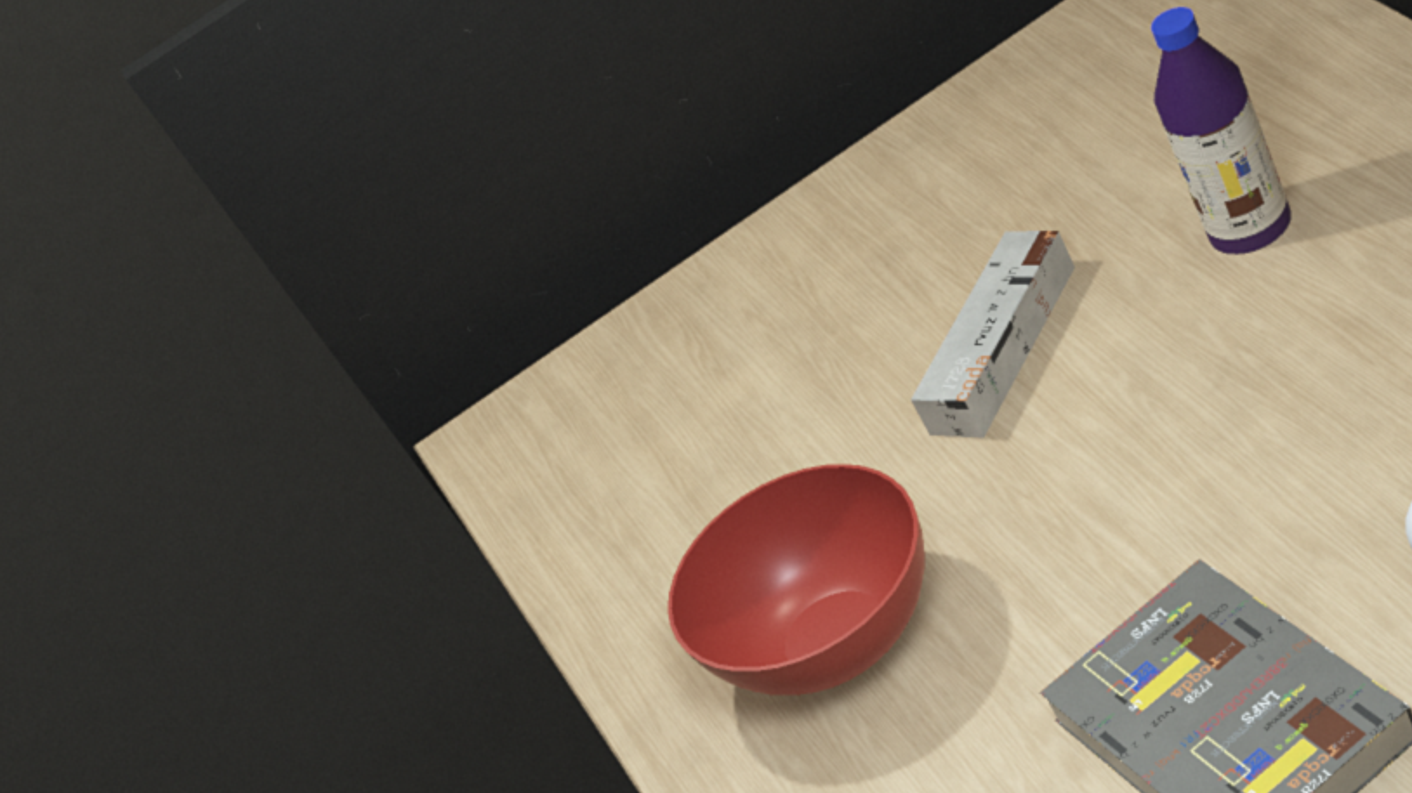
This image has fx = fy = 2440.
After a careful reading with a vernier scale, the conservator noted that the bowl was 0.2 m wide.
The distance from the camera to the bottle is 1.9 m.
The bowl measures 0.2 m across.
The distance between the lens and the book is 1.6 m.
